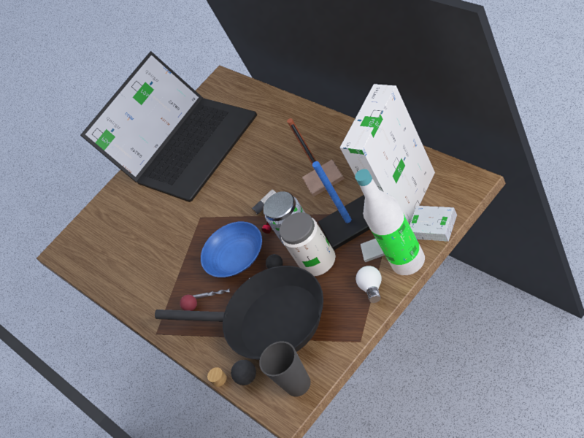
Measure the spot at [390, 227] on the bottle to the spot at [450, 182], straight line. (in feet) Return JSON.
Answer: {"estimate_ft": 1}
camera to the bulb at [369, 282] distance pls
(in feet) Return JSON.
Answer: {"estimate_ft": 7}
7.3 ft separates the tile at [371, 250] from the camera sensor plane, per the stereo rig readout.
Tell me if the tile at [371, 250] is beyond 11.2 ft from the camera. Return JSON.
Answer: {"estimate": false}
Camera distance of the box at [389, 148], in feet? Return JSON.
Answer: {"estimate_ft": 6.9}
